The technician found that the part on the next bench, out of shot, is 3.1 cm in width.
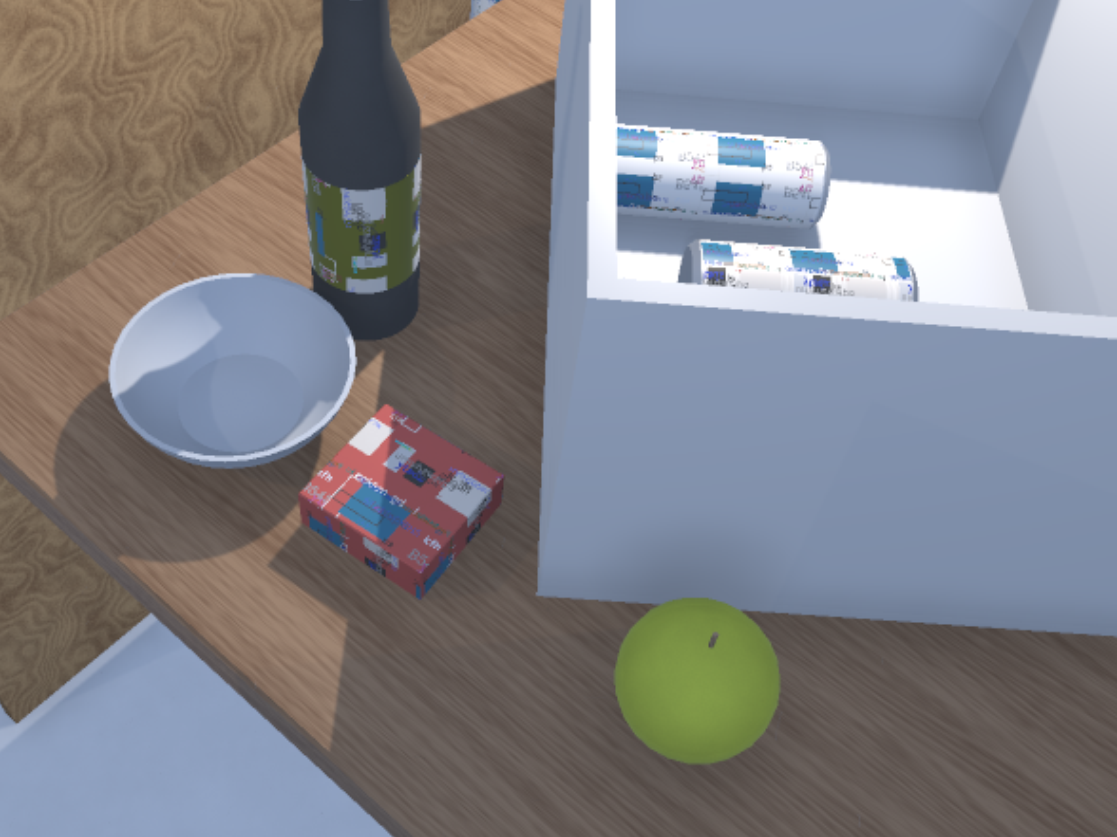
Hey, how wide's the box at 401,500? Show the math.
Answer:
Depth ≈ 63.2 cm
Opposite edges: (337, 454), (468, 542)
Size in the image = √((468 − 337)² + (542 − 454)²) = 158 px
Focal length ≈ 1270 px
Real size = depth × size in the image ÷ focal length = 63.2 × 158 ÷ 1270 = 7.9 cm
